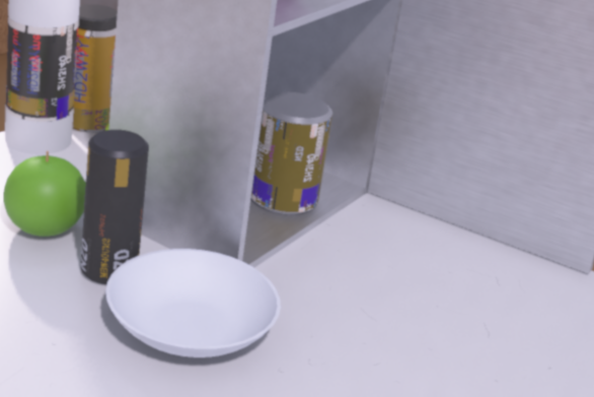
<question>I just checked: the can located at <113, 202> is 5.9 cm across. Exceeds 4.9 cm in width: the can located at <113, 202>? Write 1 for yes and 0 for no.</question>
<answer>1</answer>
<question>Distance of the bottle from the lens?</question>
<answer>The depth is 126.4 cm.</answer>
